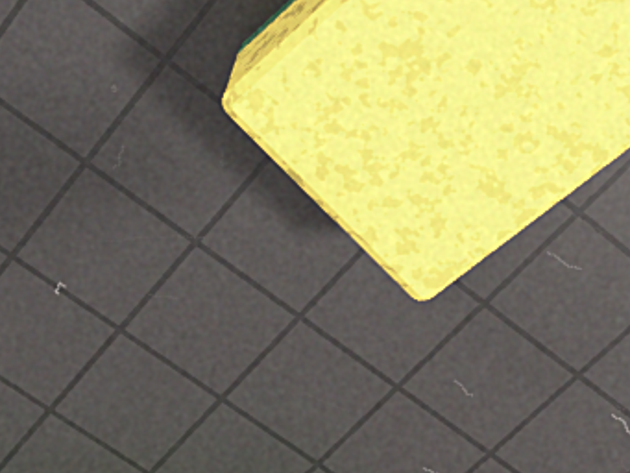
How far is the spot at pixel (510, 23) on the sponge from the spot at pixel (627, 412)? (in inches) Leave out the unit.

4.8

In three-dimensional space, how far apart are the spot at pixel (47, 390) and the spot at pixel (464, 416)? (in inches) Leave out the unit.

4.2

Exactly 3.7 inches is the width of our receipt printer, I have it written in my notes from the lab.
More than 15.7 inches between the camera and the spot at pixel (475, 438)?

Nope

